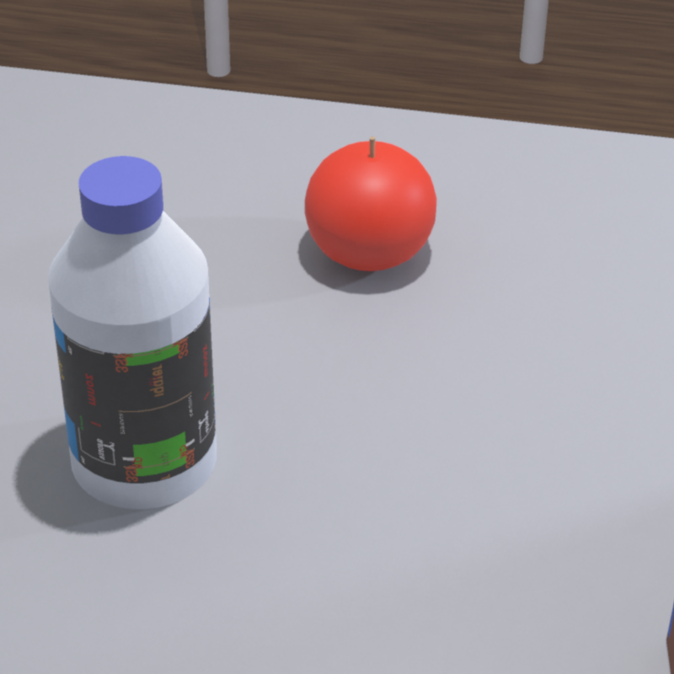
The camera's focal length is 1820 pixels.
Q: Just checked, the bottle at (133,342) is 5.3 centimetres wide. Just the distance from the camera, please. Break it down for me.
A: Real size ≈ 5.3 cm (from the question)
Opposite edges: (55, 337), (210, 327)
Apparent size = √((210 - 55)² + (337 - 327)²) = 155 px
Distance from the camera = focal length · real size / apparent size = 1820 · 5.3 / 155 = 62.2 cm
